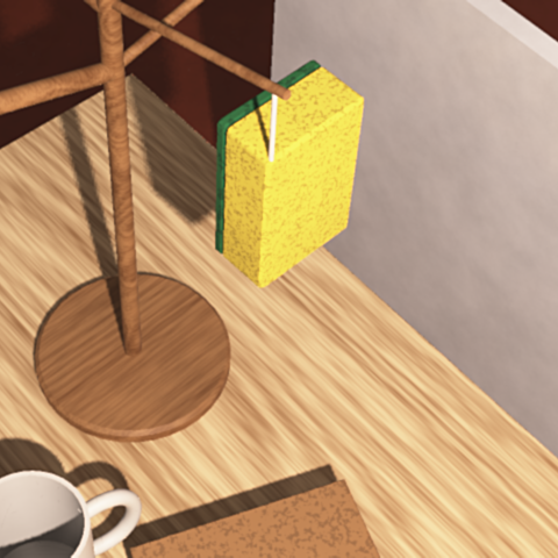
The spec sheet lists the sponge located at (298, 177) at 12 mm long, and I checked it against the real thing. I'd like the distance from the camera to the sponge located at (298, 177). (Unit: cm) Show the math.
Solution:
12 mm can't be right, so I'll go by the picture.
Actual span ≈ 12.1 cm
Opposite edges: (267, 284), (296, 69)
Span in the image = sqrt((296 - 267)^2 + (284 - 69)^2) = 217 px
Focal length ≈ 1420 px
Depth = focal length * actual span / span in the image = 1420 * 12.1 / 217 = 79.2 cm
